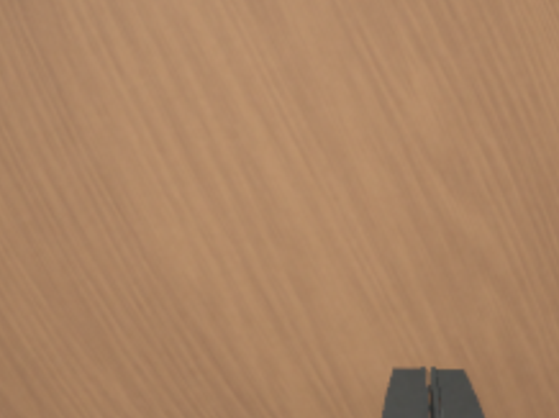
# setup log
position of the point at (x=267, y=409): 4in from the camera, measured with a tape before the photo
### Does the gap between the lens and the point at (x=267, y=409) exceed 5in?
No

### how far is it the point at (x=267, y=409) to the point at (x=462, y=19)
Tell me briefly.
3in

